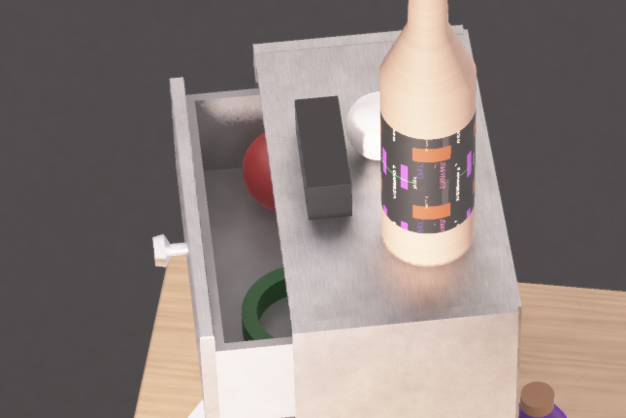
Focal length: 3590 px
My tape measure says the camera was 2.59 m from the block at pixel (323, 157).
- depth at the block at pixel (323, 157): 2.59 m.
